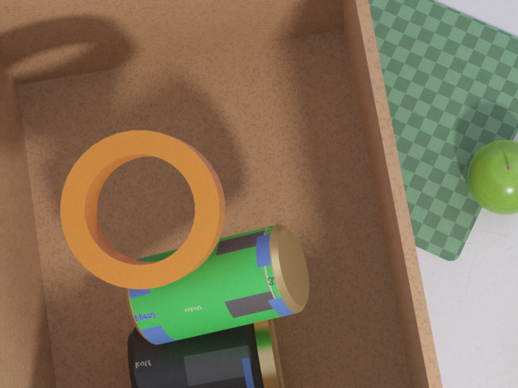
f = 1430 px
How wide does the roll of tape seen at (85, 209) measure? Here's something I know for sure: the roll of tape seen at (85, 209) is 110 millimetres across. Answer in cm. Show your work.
True size = 11.0 cm, as given
So the width is 11.0 cm.
